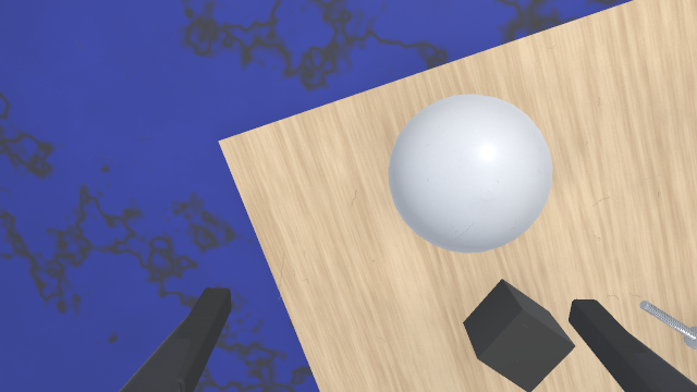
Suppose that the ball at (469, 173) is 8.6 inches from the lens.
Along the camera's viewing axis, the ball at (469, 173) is 8.6 inches out.
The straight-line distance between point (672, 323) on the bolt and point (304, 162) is 11.1 inches.
